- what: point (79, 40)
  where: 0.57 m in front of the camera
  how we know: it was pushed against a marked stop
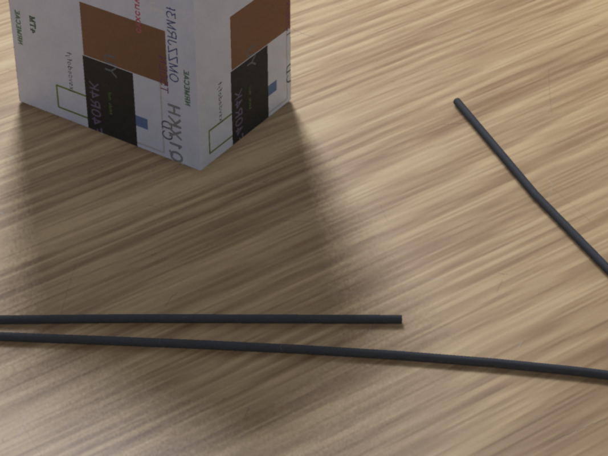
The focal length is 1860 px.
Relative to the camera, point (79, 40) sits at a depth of 0.57 m.
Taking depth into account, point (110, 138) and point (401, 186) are 0.094 m apart.
